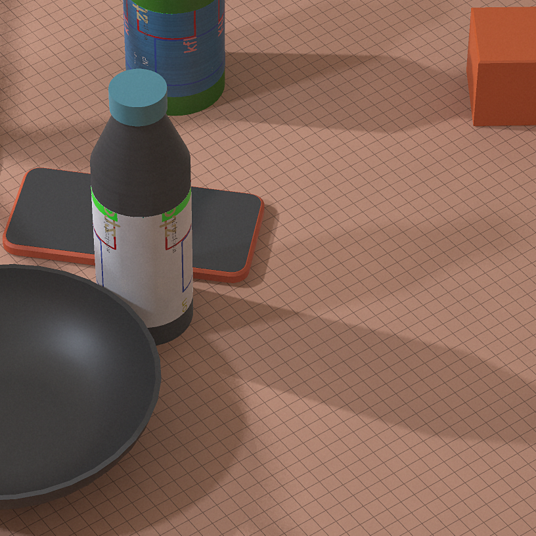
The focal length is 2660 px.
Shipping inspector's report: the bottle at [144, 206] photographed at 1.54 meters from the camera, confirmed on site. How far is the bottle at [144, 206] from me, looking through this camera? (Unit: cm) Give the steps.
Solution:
Depth = 154.0 cm (as stated)
There's nothing to calculate: the depth is 154.0 cm.
